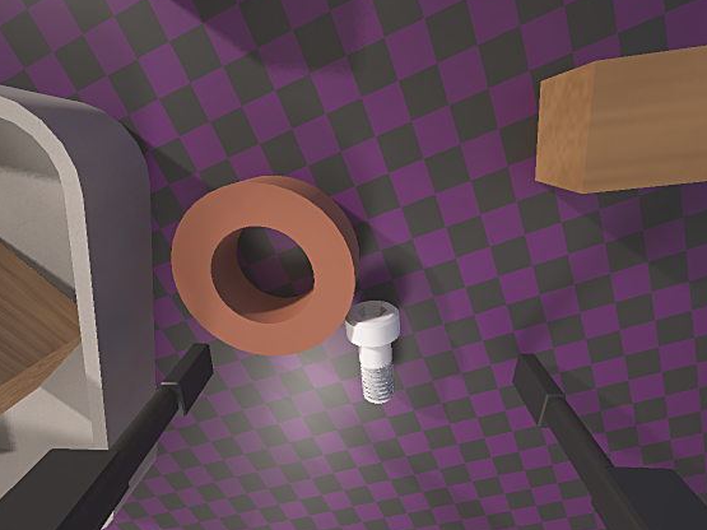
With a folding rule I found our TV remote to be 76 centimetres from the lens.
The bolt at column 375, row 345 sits 11 centimetres from the camera.
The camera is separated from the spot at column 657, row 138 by 7.4 centimetres.
